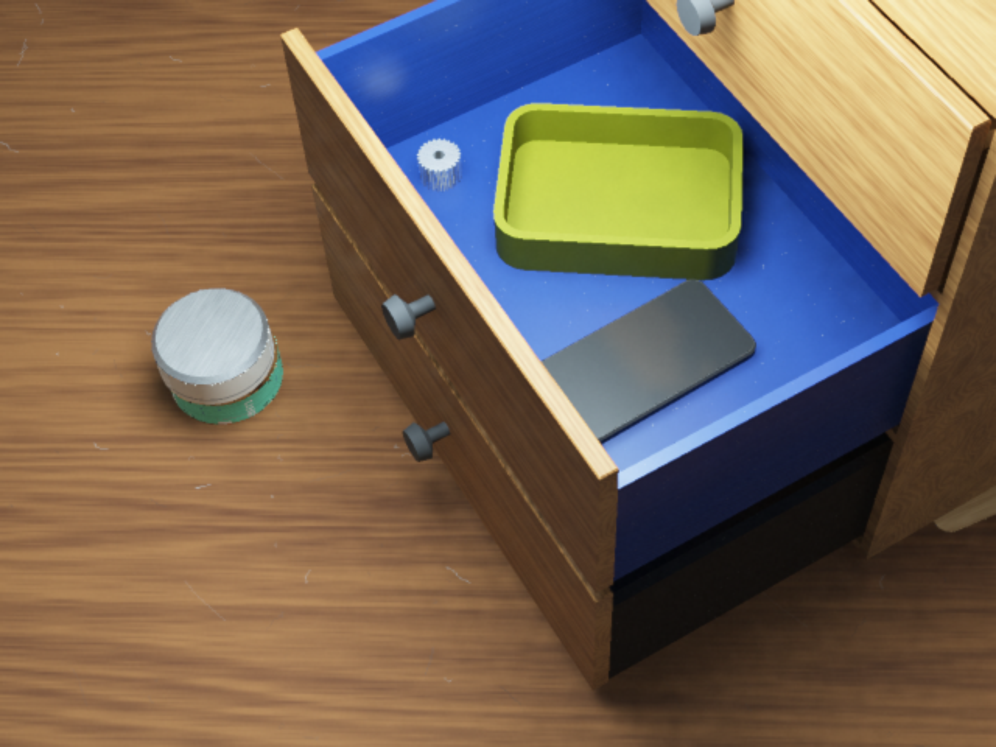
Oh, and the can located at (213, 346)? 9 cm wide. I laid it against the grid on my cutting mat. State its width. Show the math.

Physical size ~ 9.0 cm (from the question)
Answer: 9.0 cm
